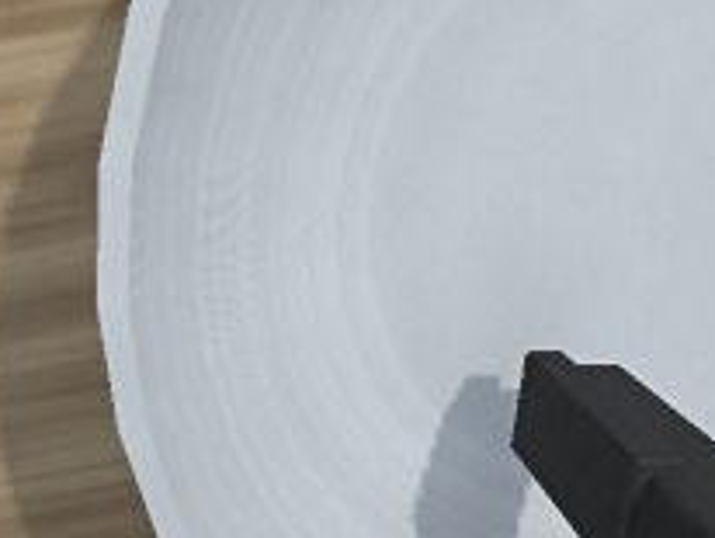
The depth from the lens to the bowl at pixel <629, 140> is 0.12 metres.
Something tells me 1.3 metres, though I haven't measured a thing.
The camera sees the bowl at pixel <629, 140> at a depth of 0.12 metres.
